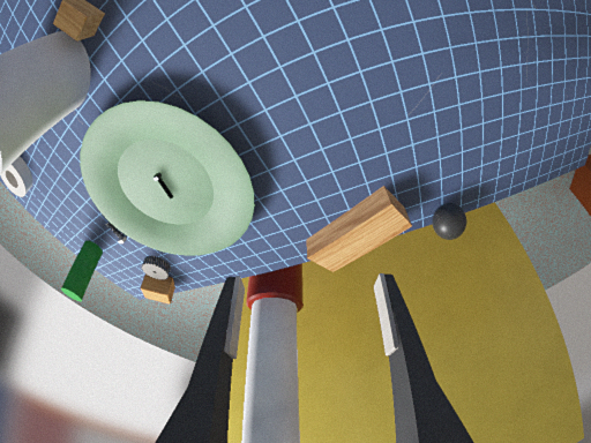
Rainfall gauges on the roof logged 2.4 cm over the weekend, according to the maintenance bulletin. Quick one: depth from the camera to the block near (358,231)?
23.5 cm
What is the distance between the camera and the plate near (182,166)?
20.5 cm
